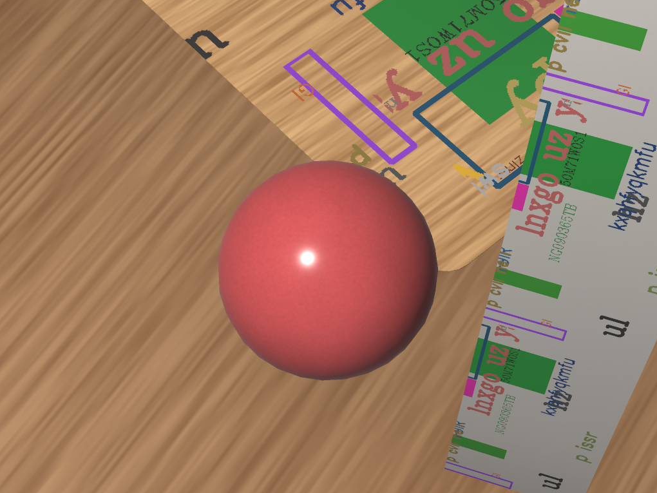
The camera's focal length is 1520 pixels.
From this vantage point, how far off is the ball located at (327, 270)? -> 36.5 cm
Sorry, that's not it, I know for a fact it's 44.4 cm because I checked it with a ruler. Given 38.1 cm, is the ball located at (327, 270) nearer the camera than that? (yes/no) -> No
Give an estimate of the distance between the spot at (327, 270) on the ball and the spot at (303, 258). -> 0.8 cm
